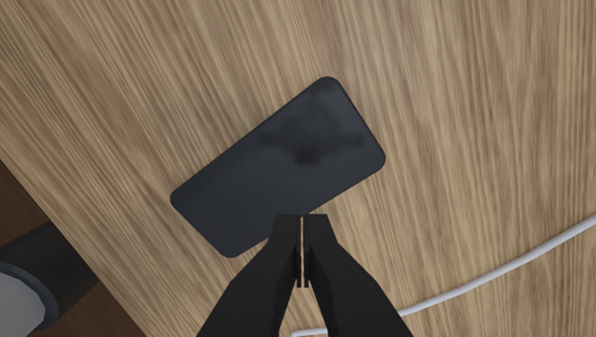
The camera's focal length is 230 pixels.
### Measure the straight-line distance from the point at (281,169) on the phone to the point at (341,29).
97mm

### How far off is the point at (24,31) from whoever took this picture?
152mm

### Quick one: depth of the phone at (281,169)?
167mm

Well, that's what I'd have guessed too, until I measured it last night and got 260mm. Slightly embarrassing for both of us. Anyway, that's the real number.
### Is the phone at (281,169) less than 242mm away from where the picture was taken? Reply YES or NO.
NO

